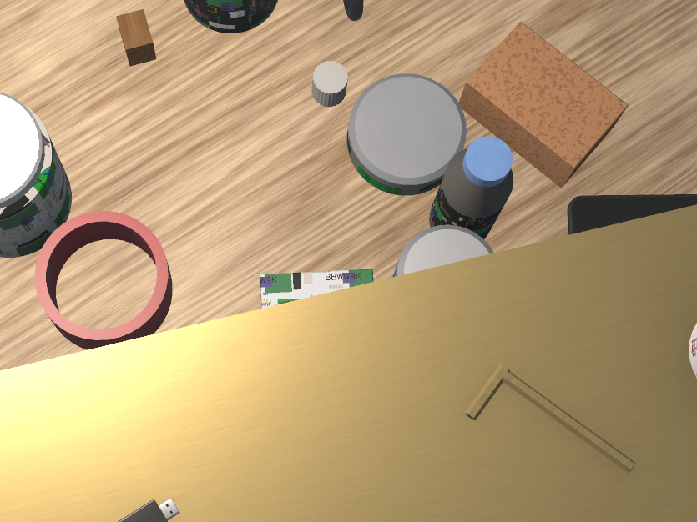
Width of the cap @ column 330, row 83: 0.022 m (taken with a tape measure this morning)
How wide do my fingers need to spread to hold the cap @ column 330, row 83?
0.022 m
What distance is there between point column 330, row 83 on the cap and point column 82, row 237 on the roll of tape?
0.181 m
